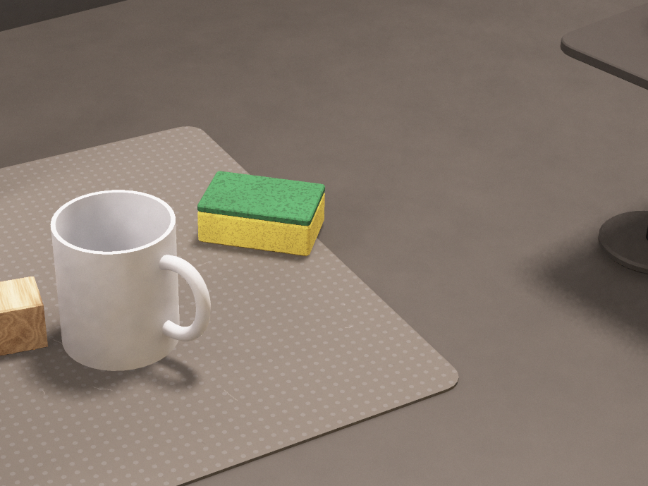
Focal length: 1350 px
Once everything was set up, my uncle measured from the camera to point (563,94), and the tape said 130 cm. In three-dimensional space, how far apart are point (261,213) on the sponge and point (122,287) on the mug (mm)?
About 179 millimeters.
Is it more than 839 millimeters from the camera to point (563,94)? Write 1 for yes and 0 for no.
1
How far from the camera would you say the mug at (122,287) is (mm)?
About 878 millimeters.
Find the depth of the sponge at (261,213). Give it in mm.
About 1028 millimeters.
